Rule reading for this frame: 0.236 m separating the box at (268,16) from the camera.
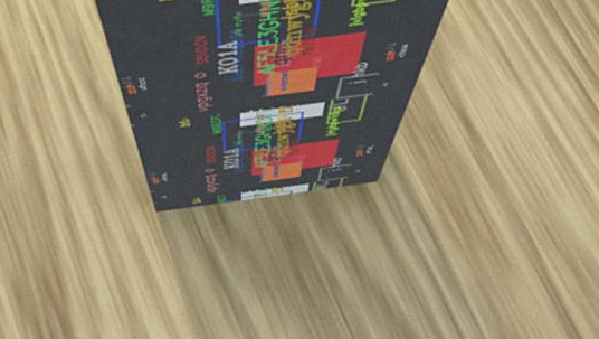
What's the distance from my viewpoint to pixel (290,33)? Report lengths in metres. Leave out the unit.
0.246

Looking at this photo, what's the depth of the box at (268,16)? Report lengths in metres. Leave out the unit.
0.236

